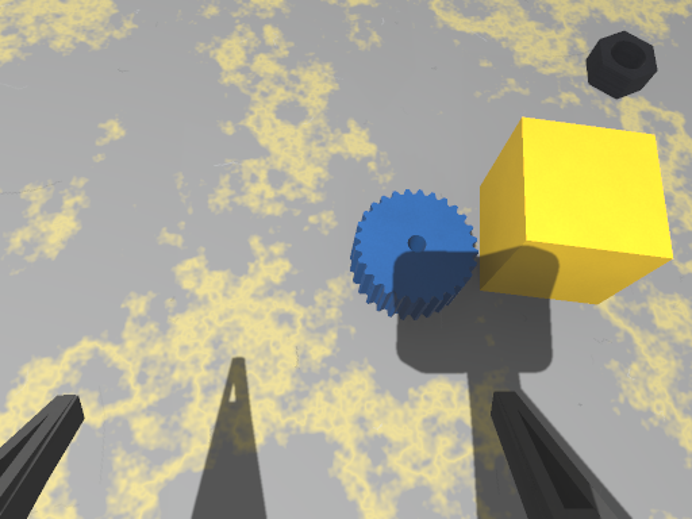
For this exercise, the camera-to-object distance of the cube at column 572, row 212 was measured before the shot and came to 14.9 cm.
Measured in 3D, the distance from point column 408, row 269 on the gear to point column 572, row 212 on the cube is 4.8 cm.
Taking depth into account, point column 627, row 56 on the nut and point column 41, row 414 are 23.7 cm apart.
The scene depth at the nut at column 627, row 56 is 22.1 cm.
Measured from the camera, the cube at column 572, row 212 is 14.9 cm away.
